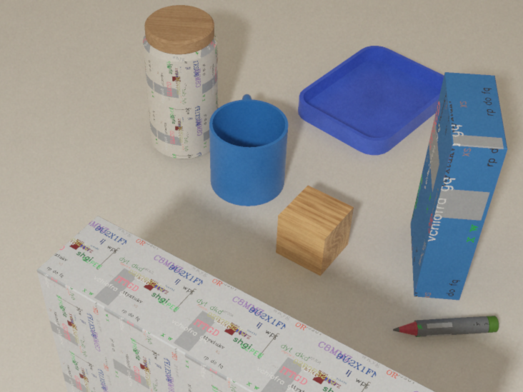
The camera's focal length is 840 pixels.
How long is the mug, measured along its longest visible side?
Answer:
about 115mm
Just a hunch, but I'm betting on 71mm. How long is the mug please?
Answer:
about 115mm
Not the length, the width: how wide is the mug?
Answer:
about 75mm
